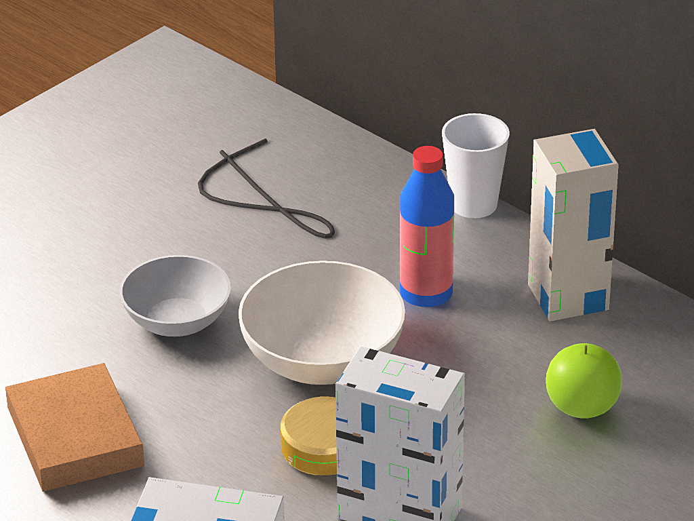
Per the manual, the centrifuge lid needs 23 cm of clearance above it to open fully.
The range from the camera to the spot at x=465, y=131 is 284 cm.
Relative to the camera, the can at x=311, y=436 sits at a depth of 251 cm.
